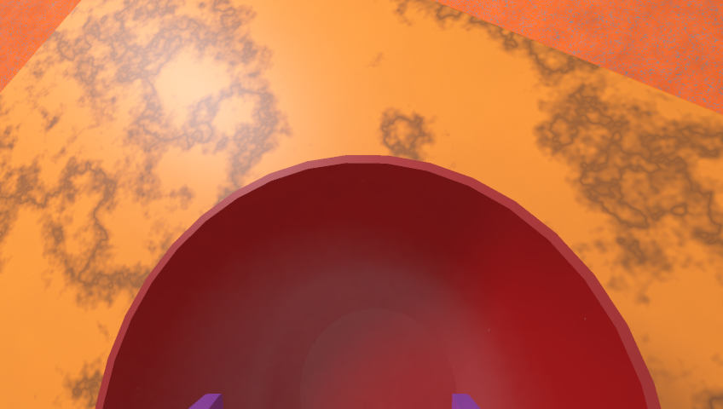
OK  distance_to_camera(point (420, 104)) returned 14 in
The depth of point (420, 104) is 14 in.
